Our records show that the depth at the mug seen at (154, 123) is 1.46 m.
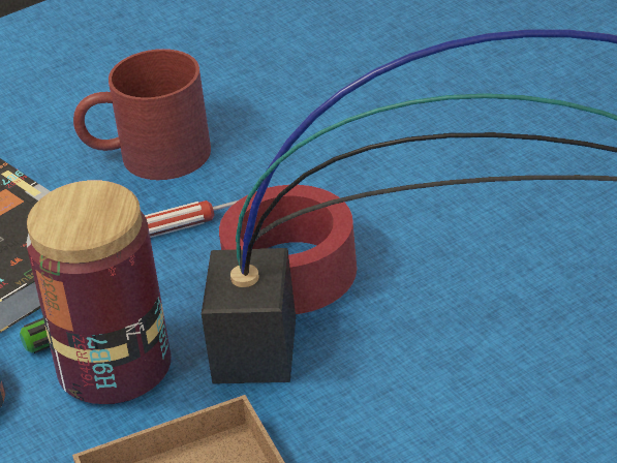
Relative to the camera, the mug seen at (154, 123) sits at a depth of 1.46 m.
